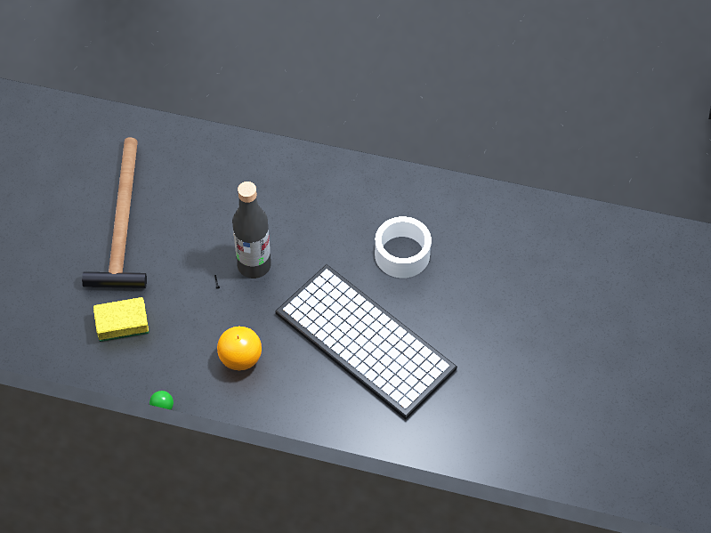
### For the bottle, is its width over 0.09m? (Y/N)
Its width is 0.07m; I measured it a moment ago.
N.

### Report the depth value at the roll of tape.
3.27m.

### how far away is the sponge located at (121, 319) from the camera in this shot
3.16m.

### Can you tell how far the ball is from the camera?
3.06m.

